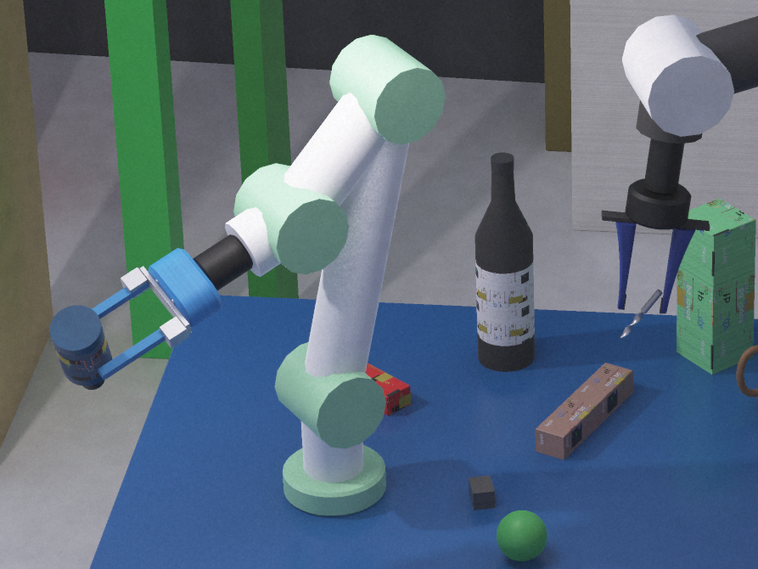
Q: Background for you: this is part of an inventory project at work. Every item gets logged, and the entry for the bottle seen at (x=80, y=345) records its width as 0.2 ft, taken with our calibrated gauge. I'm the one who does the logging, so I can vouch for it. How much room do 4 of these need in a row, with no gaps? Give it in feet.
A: Going by the figure you gave, it's 0.8 ft.
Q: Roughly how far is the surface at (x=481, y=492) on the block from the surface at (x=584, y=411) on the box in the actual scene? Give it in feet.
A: It comes to 0.7 ft.
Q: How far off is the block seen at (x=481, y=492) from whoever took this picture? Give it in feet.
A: That's 15.4 ft.
